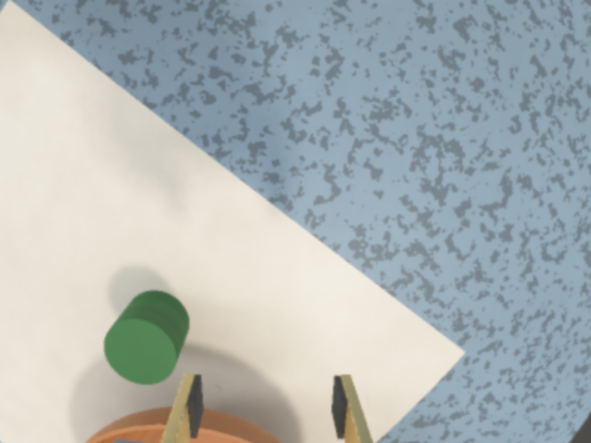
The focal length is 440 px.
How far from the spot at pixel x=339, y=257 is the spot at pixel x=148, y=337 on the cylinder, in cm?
12
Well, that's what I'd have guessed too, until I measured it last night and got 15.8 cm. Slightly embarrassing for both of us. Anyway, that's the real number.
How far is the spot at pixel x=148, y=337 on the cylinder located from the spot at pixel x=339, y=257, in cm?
15.8
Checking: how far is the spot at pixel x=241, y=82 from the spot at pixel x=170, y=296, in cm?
17.8
